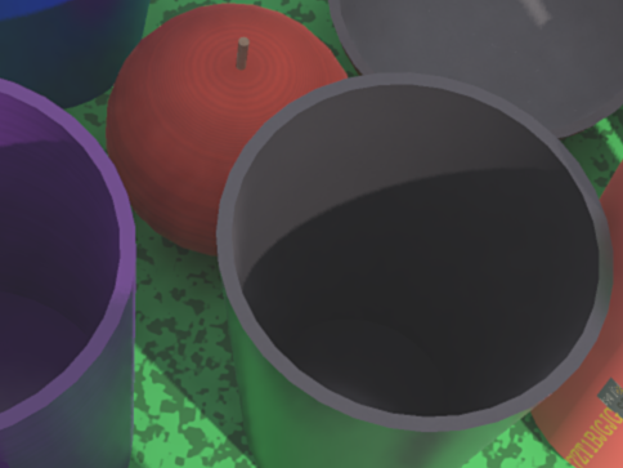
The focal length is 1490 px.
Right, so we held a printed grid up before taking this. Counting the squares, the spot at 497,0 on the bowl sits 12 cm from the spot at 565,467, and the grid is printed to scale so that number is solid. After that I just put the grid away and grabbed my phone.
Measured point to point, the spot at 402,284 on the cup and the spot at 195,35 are 6.7 cm apart.
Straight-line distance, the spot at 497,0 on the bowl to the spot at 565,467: 12 cm.
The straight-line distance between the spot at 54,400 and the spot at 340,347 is 10.7 cm.
